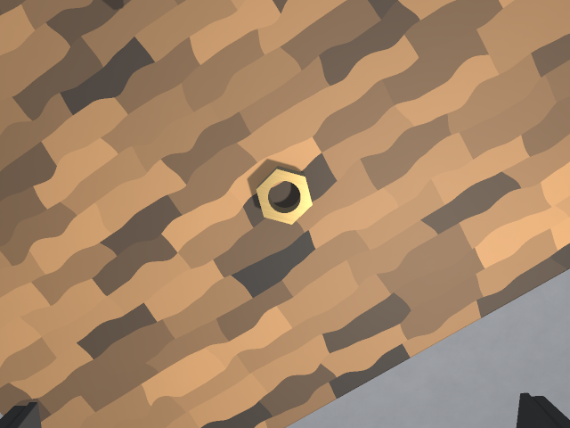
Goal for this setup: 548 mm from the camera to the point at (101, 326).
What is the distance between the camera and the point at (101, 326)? 417 mm.
